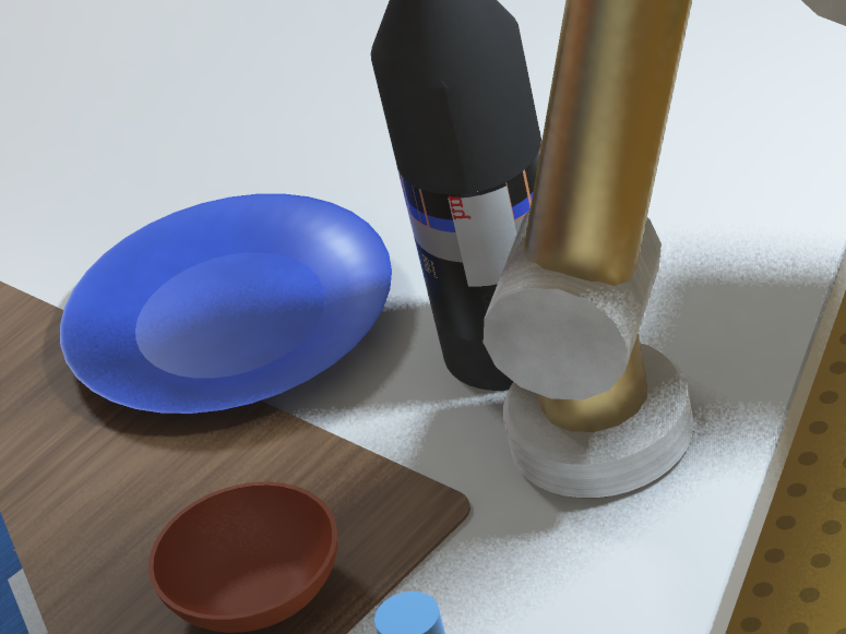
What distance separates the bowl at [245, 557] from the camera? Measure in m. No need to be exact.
1.7
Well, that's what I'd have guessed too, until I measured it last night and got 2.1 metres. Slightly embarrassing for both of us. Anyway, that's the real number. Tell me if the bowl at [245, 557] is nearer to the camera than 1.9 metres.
No.
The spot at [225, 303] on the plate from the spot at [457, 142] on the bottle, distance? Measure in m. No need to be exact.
0.4
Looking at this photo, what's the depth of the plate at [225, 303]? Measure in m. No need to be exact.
2.3
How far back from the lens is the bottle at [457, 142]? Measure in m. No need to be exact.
2.1
